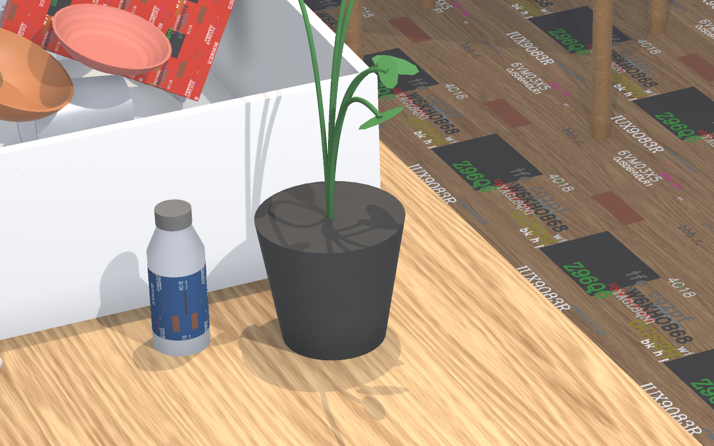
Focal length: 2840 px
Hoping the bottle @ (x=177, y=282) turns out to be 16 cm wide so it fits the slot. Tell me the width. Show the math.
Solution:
Depth ≈ 230.1 cm
Opposite edges: (148, 279), (206, 275)
Size in pixels = √((206 − 148)² + (279 − 275)²) = 58 px
Physical size = depth × size in pixels / focal length = 230.1 × 58 / 2840 = 4.7 cm
